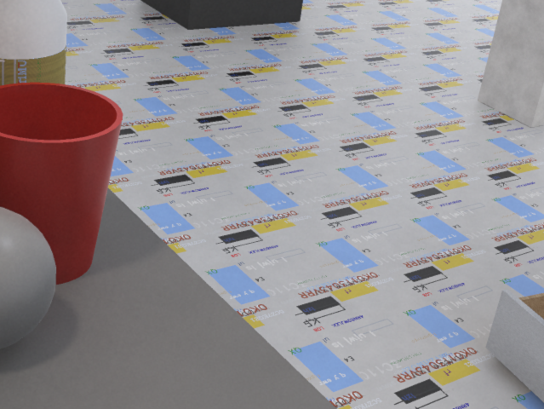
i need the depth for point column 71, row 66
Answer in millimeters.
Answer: 2654
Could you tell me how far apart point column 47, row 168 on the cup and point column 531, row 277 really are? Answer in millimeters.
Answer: 1632
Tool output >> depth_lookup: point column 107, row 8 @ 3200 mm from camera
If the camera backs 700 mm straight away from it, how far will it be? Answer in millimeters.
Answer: 3900
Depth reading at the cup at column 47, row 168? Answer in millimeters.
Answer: 440
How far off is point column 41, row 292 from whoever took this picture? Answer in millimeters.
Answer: 411
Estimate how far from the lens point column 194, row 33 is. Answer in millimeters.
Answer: 3078
